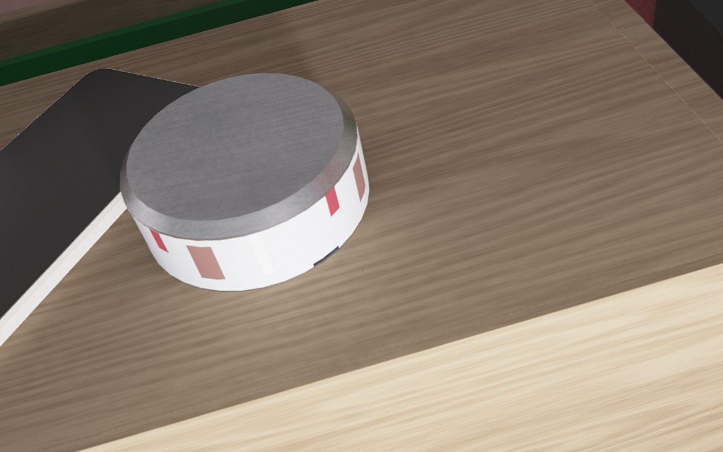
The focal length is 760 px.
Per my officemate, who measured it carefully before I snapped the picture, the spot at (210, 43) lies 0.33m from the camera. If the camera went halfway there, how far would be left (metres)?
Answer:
0.165m
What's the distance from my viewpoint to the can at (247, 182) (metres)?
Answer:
0.216m
